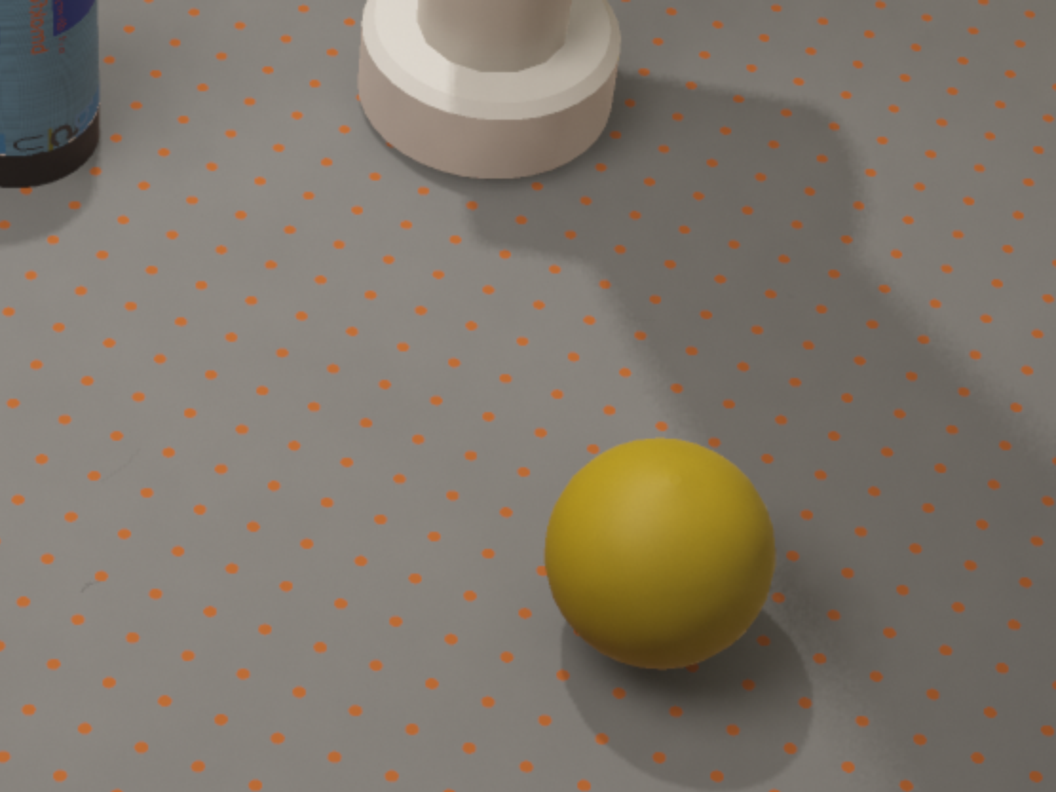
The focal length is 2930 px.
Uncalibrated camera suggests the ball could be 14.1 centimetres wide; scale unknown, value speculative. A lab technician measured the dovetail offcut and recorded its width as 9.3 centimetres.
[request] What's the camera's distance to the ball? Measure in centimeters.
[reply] Somewhere near 81.4 cm.
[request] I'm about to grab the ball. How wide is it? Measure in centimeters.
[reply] 6.5 cm wide.
